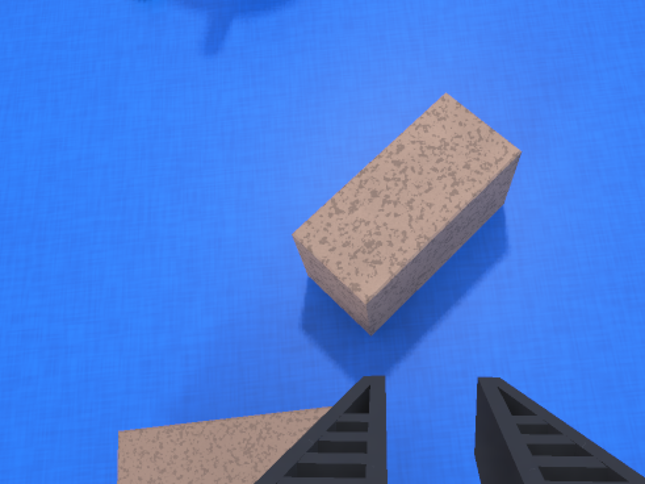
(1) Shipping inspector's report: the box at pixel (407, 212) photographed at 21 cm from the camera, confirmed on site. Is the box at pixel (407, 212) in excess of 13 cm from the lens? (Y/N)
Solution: Y.
